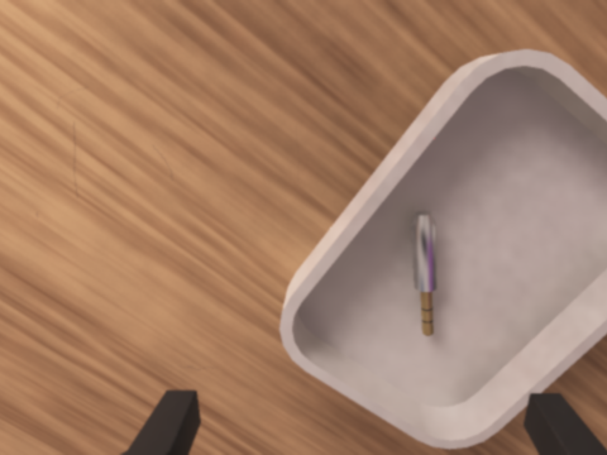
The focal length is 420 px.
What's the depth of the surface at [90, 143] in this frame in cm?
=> 22.2
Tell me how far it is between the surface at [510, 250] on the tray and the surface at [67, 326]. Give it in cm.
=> 25.9
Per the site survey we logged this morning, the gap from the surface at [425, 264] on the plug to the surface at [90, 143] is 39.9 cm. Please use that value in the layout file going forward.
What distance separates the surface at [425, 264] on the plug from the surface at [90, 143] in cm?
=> 39.9
